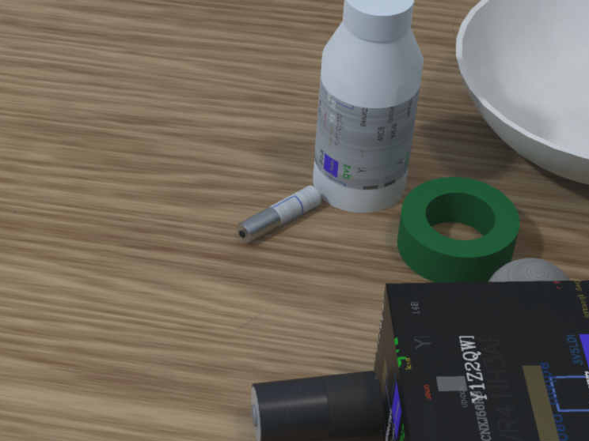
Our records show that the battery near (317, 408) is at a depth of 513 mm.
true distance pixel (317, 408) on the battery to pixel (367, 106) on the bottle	148 mm
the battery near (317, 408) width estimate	25 mm
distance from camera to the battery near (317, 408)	513 mm
